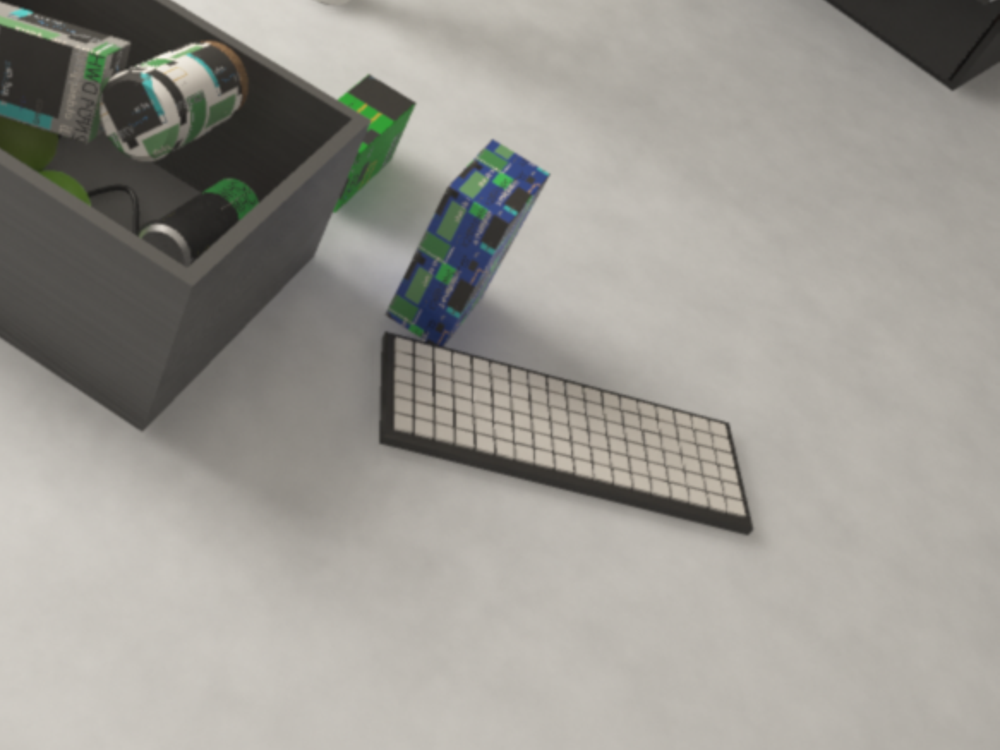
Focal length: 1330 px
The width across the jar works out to 7 cm.
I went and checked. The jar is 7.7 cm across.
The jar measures 7.7 cm across.
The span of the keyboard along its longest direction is 39.2 cm.
